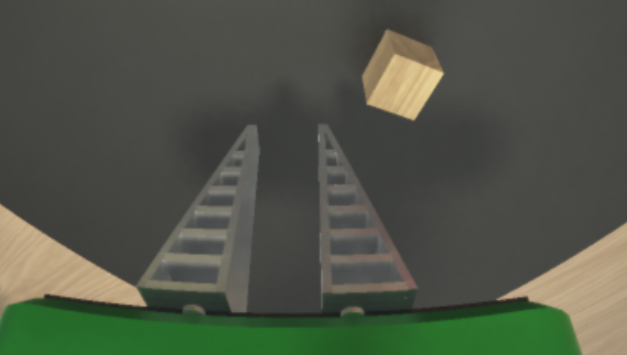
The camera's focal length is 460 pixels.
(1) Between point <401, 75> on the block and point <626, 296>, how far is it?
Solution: 37 cm
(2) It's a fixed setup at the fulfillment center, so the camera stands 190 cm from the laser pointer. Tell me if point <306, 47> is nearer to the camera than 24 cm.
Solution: Yes
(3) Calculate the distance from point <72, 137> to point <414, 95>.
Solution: 18 cm
